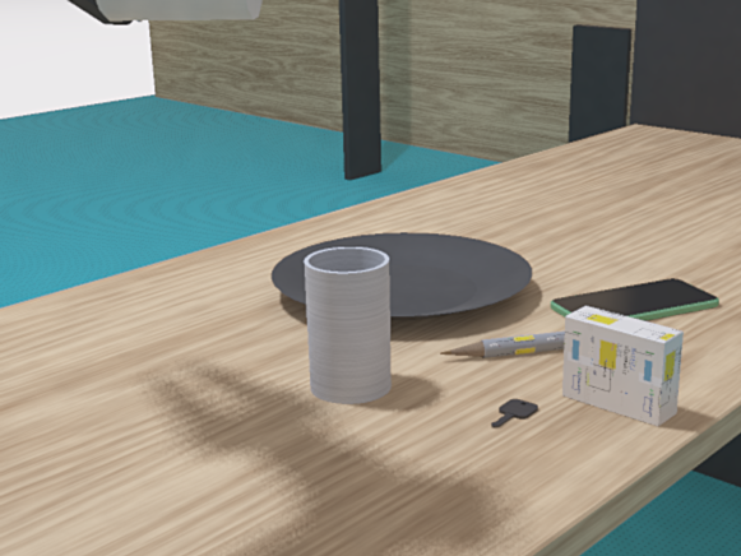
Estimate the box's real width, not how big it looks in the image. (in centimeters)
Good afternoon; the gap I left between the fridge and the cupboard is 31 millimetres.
9
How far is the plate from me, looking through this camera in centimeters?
114.3
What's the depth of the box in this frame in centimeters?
81.8
